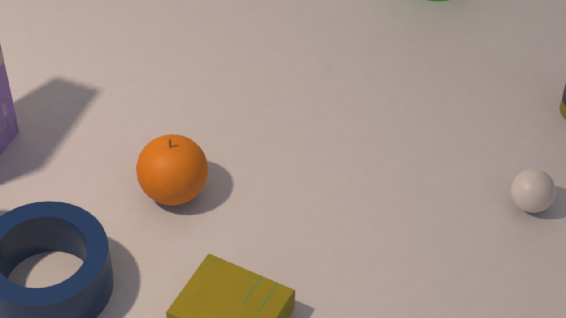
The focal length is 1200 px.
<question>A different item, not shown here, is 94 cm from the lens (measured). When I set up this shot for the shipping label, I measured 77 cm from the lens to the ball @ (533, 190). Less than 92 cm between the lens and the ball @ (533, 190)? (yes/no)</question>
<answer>Yes</answer>
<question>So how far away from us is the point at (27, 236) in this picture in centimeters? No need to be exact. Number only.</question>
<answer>75</answer>
